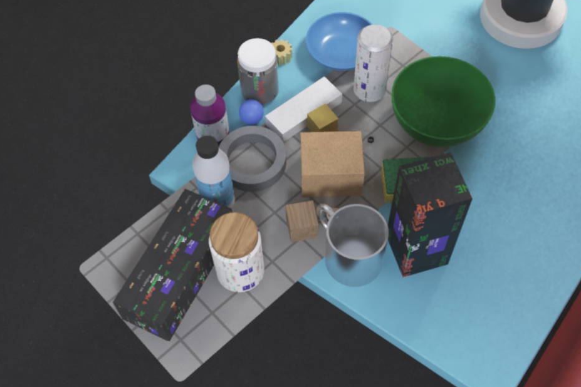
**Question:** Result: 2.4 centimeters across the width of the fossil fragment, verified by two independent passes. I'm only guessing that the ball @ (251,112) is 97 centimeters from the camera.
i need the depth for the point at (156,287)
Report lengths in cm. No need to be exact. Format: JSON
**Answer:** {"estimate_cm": 106}

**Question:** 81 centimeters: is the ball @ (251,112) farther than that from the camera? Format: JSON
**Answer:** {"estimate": true}

